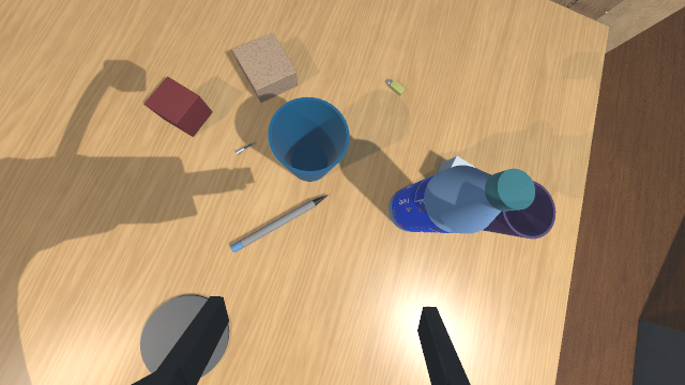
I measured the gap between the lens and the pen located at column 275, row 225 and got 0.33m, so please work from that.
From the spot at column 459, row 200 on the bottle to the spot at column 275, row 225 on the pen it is 0.228m.
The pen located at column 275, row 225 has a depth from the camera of 0.33m.
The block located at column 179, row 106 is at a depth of 0.302m.
